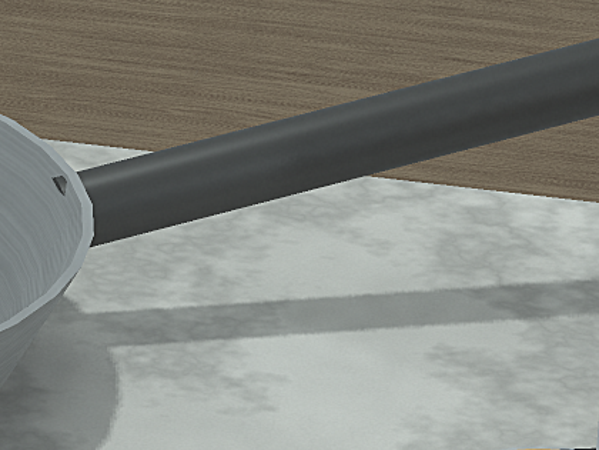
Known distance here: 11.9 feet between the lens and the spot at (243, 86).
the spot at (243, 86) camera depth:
11.9 feet
